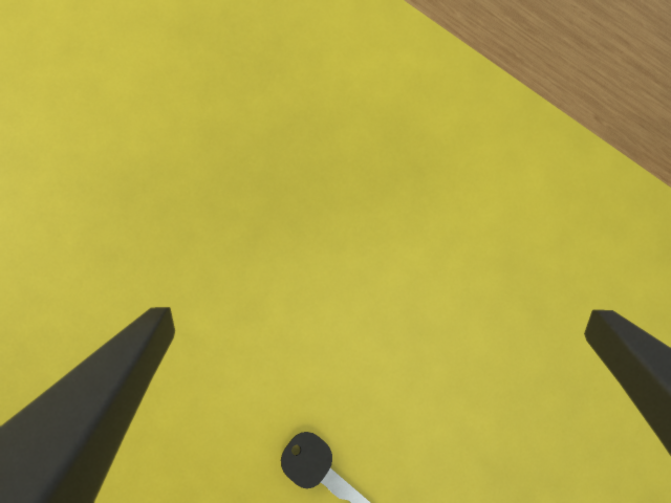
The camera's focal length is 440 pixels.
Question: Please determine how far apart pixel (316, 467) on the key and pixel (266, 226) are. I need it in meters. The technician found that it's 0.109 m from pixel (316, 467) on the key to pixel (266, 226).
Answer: 0.109 metres.

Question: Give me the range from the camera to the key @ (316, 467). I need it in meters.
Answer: 0.181 metres.

